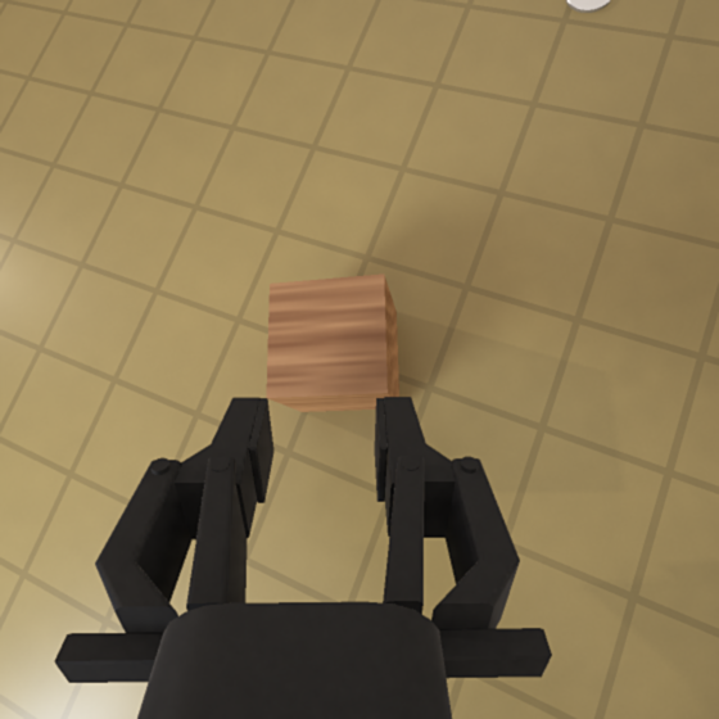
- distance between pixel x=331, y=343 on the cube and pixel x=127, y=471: 129 millimetres.
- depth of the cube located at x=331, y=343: 181 millimetres.
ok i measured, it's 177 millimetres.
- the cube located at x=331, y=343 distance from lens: 177 millimetres.
